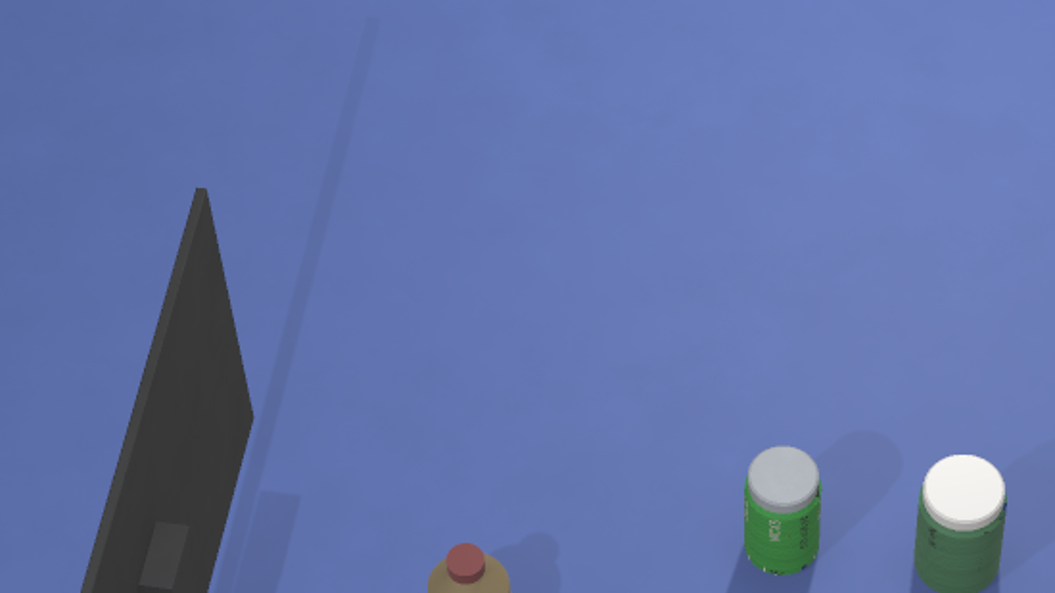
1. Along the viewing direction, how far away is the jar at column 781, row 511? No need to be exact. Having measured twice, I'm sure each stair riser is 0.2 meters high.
2.9 meters
